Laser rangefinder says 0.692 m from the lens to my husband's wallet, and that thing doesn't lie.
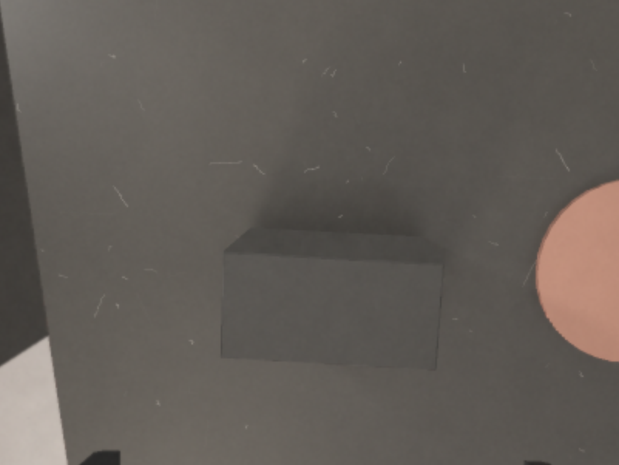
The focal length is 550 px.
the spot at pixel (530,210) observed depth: 0.27 m.
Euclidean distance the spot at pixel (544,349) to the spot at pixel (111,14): 0.273 m.
